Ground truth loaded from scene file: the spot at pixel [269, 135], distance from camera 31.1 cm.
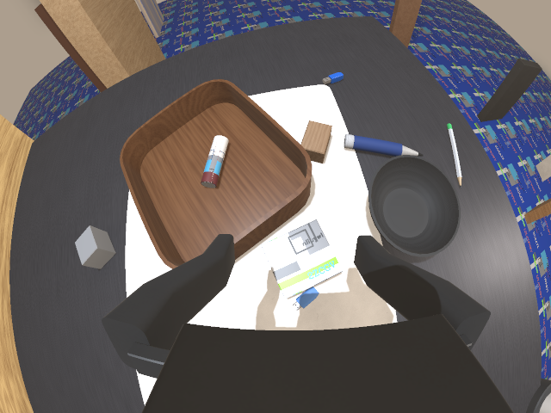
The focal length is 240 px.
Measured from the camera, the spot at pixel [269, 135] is 31.1 cm away.
